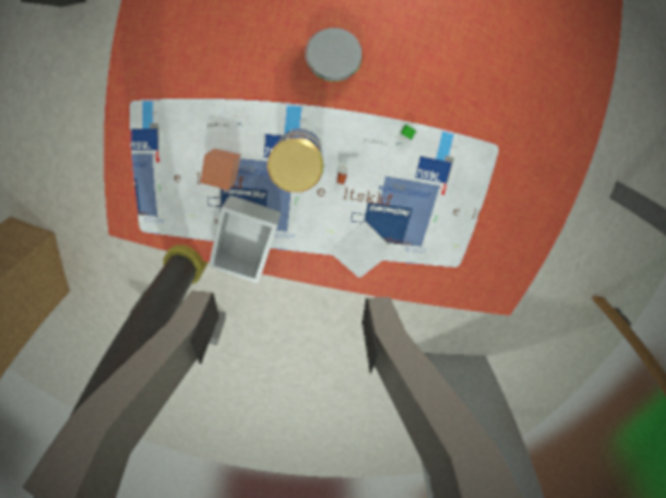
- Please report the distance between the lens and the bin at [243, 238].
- Around 52.8 cm.
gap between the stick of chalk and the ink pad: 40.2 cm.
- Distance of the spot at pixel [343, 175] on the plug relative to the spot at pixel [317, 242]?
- Around 14 cm.
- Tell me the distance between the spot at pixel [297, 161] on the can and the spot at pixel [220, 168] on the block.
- I'd say 14 cm.
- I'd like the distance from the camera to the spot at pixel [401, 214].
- Roughly 52.3 cm from the viewpoint.
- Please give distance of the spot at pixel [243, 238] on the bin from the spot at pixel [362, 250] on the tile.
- It's about 22.5 cm.
